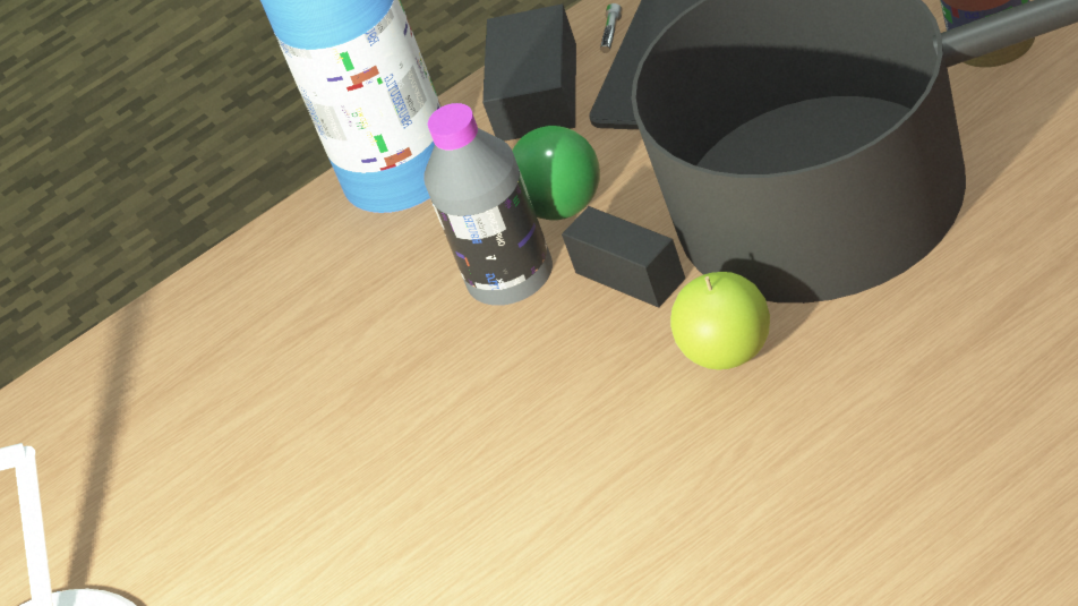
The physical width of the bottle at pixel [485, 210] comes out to 0.06 meters.
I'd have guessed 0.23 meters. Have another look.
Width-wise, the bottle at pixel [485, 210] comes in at 0.06 meters.
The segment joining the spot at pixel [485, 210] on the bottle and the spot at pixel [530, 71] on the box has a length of 0.19 meters.
